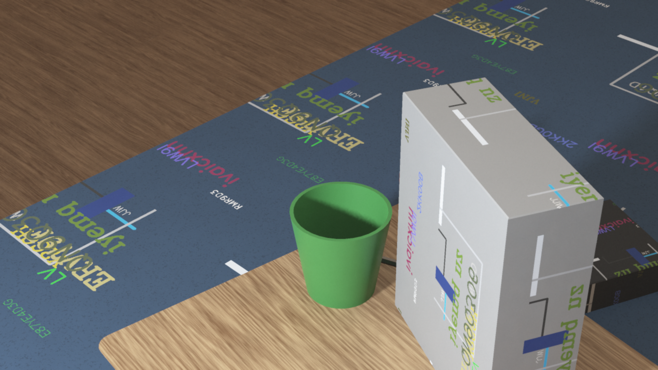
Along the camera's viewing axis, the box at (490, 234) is 65.1 centimeters out.
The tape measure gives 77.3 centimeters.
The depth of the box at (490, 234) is 77.3 centimeters.
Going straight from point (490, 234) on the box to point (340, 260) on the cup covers 22.3 centimeters.
